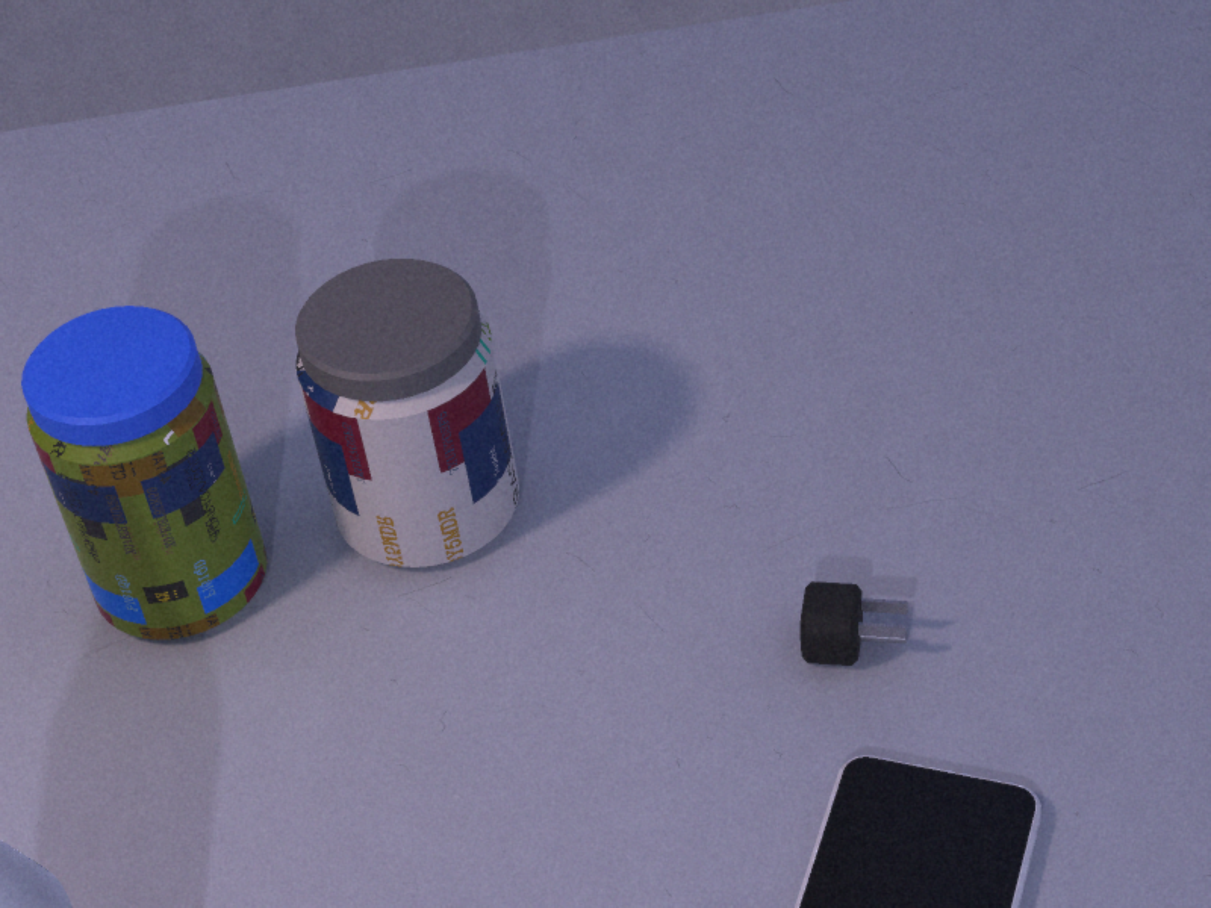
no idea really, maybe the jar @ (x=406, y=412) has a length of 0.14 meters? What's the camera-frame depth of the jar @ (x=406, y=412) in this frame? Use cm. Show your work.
True size ≈ 13.0 cm
Edge pixels: (371, 262), (445, 561)
Size in pixels = √((445 − 371)² + (561 − 262)²) = 308 px
Focal length ≈ 2300 px
Distance = focal length × true size / size in pixels = 2300 × 13.0 / 308 = 97.1 cm
